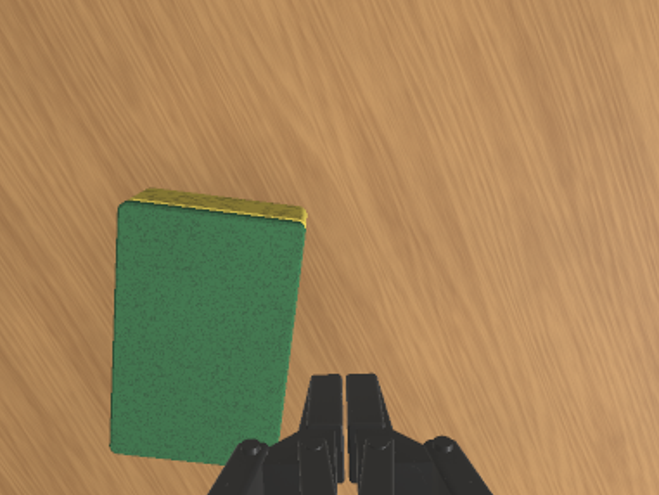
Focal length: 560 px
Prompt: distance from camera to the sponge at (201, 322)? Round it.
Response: Estimated at 8 in.

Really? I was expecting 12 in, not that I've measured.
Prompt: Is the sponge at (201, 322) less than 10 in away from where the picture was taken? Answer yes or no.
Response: yes

